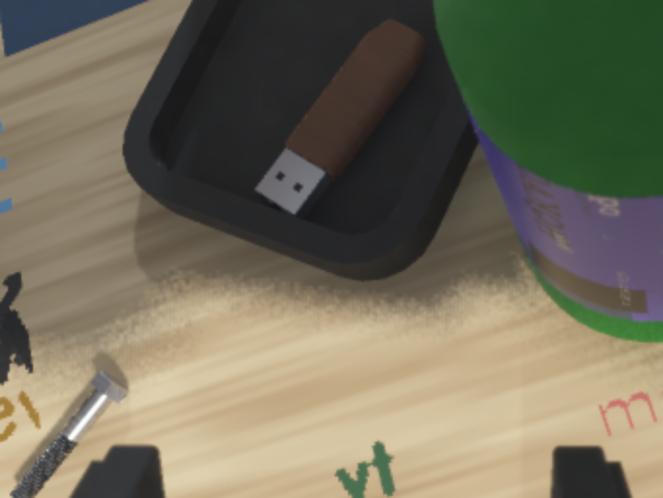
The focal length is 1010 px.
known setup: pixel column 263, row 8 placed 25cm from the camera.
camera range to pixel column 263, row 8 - 25cm
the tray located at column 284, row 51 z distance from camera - 24cm
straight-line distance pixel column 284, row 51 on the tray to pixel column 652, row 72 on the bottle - 14cm
